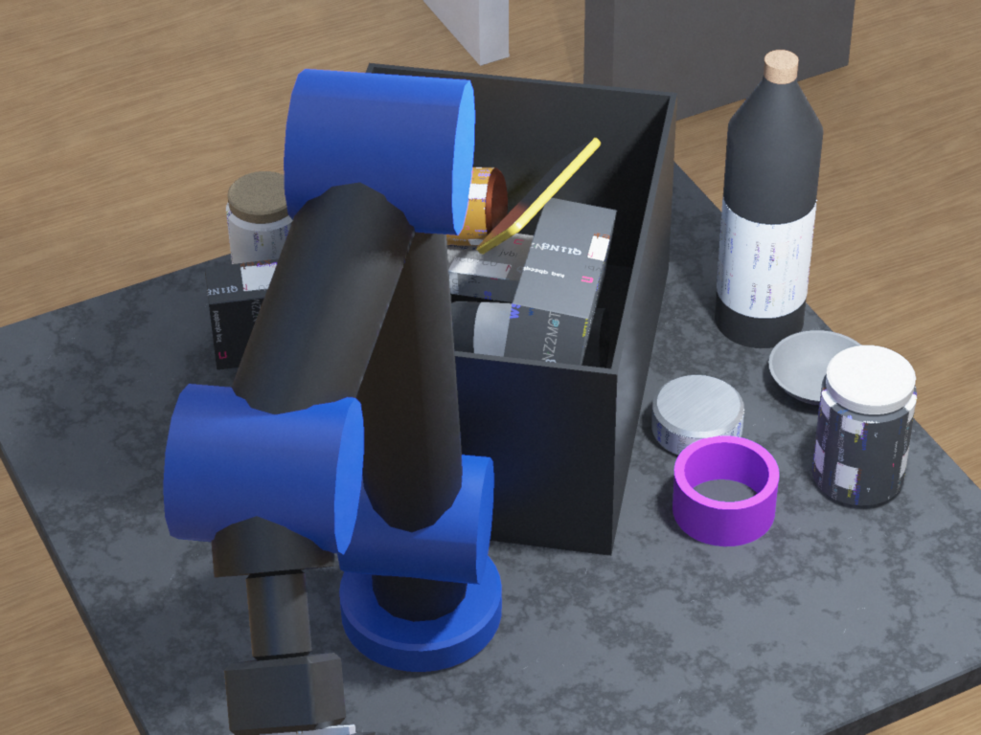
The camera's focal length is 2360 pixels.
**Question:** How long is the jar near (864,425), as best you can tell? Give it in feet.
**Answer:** 0.5 feet

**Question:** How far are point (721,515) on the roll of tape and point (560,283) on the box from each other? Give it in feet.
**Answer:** 0.8 feet

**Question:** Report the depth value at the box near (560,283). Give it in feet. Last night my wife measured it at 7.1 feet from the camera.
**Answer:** 7.1 feet

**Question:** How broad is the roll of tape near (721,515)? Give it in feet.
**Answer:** 0.3 feet

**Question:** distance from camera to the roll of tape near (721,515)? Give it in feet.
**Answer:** 7.3 feet

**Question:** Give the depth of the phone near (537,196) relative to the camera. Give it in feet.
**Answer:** 7.5 feet

